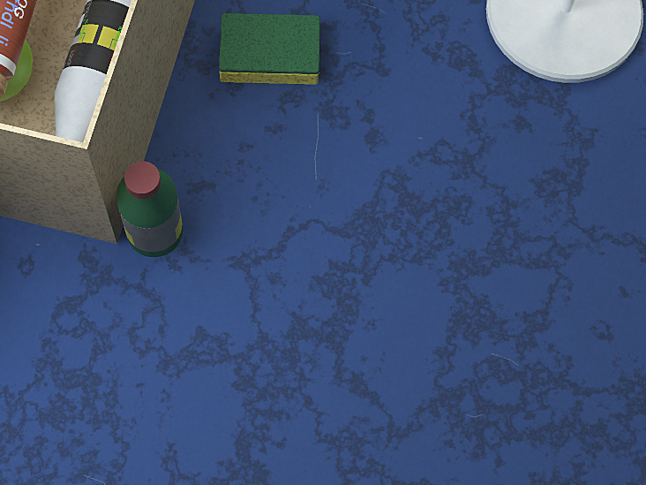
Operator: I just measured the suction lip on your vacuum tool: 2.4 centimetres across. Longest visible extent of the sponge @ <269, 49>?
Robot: 9.6 centimetres.
